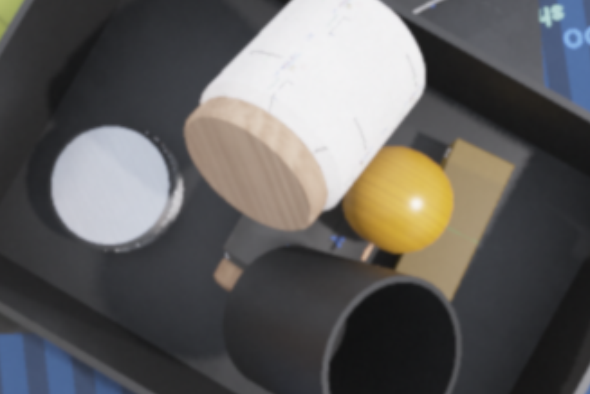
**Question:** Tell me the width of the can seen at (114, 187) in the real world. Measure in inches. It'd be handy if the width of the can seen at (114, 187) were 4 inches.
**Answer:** 3.4 inches

